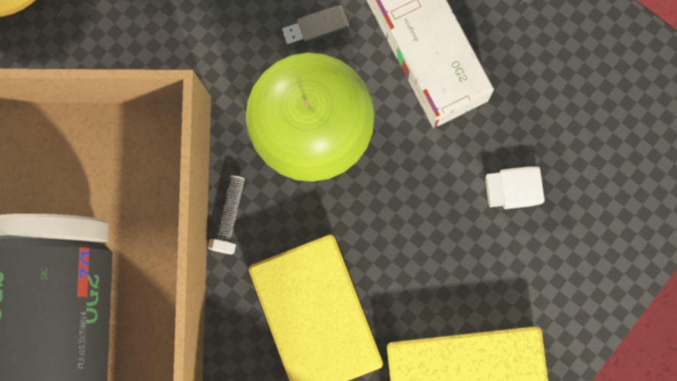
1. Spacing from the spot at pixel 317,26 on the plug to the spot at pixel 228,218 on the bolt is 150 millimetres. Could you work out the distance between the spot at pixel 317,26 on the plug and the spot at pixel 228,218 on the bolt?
150 millimetres.
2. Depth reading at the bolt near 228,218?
~726 millimetres.
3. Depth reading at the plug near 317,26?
~747 millimetres.
